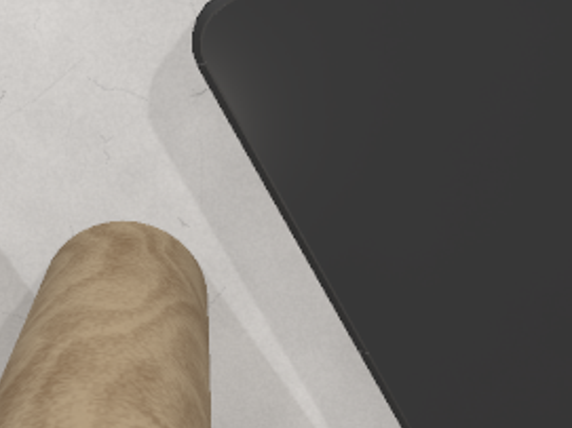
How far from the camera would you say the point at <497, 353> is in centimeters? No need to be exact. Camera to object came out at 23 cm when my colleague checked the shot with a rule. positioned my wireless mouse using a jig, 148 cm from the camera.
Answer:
23
